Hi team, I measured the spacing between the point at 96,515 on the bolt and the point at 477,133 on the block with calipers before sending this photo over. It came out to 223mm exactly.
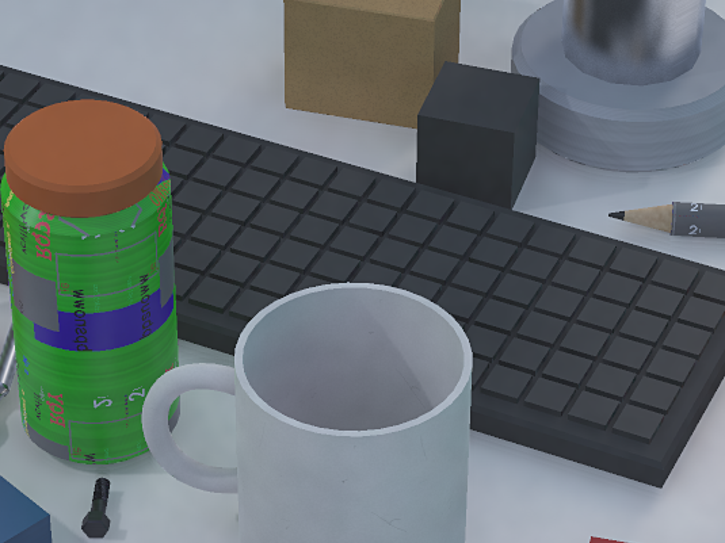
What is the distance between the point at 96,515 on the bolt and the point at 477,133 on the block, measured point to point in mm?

I get 223mm.

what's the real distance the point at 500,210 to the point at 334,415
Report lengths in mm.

140mm

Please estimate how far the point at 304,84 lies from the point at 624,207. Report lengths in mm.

I get 138mm.

